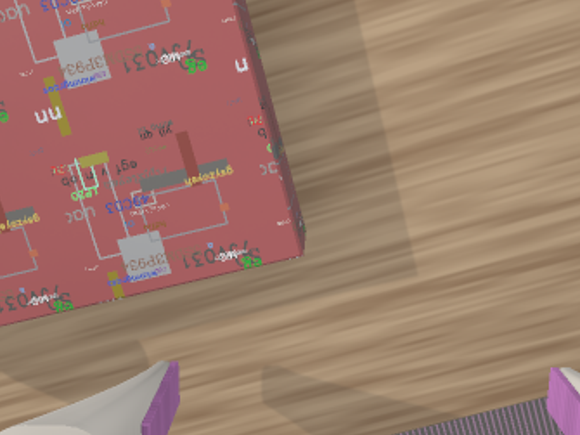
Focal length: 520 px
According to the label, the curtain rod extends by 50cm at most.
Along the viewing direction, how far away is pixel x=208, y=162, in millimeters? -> 138
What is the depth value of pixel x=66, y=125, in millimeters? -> 138
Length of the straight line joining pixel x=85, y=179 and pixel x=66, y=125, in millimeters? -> 15
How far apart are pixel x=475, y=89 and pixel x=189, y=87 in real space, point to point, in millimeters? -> 84
